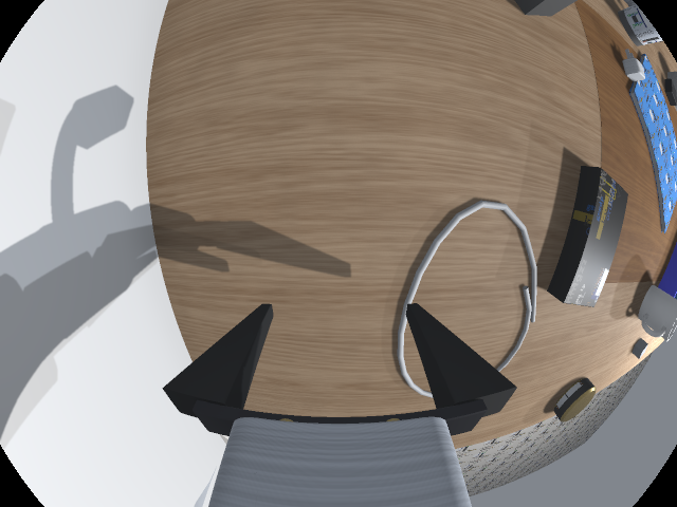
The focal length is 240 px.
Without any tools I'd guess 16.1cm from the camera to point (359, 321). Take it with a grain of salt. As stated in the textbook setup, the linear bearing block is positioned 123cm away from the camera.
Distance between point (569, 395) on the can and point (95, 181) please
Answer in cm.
About 61.8cm.
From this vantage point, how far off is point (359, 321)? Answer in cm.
About 18.5cm.
